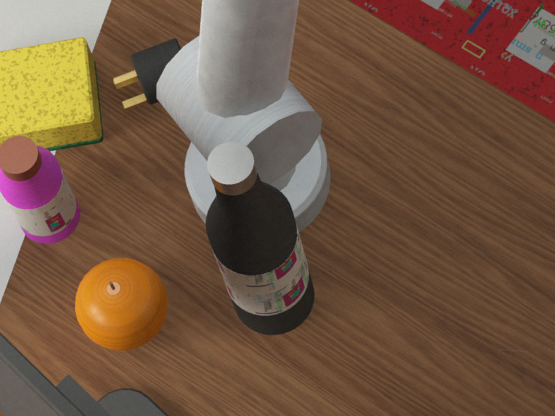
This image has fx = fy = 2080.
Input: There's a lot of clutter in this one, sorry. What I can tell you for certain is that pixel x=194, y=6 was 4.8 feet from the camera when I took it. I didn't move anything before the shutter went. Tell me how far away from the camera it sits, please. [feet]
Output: 4.8 feet.
